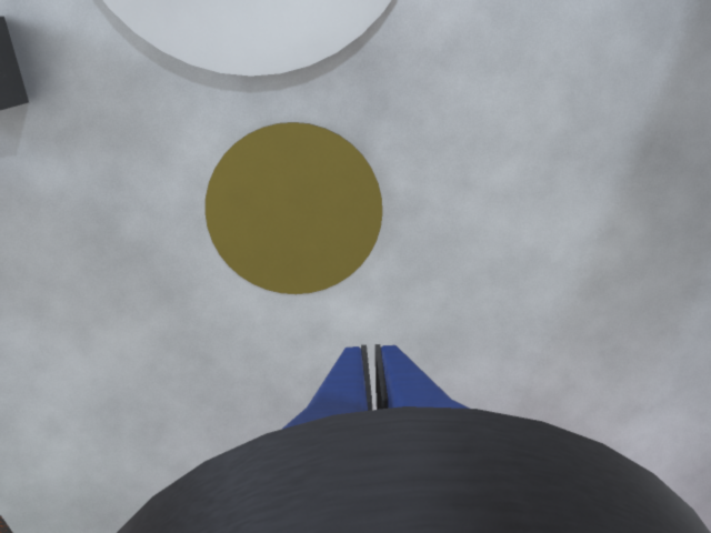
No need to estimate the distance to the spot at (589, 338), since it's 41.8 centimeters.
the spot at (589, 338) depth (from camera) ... 41.8 centimeters.
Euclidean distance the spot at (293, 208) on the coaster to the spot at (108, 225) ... 10.6 centimeters.
